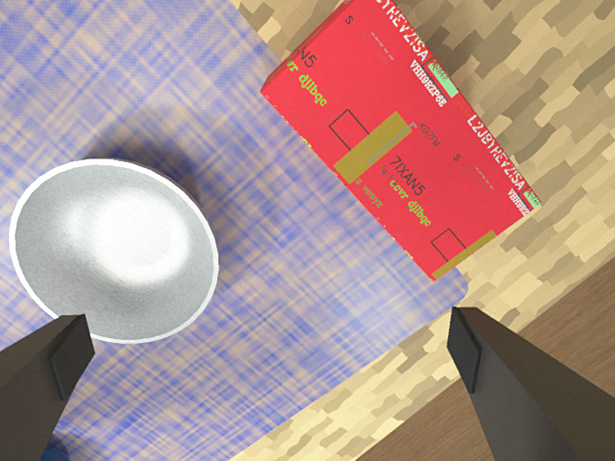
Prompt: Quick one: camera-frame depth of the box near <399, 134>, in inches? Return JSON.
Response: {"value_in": 8.1}

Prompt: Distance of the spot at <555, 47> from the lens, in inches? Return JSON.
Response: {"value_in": 11.2}

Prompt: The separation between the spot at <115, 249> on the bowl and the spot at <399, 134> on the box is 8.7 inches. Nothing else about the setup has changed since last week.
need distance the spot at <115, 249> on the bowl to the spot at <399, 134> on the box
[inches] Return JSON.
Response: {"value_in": 8.7}

